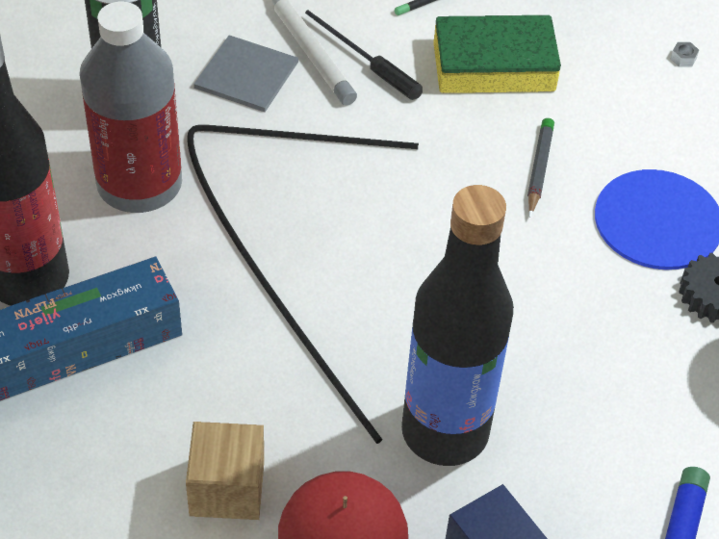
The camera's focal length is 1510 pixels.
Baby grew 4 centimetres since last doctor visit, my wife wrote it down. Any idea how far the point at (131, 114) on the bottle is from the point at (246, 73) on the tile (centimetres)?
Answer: roughly 19.1 centimetres
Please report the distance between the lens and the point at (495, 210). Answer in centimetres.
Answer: I'd say 84.1 centimetres.
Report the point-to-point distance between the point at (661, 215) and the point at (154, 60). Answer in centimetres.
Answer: Somewhere around 39.8 centimetres.
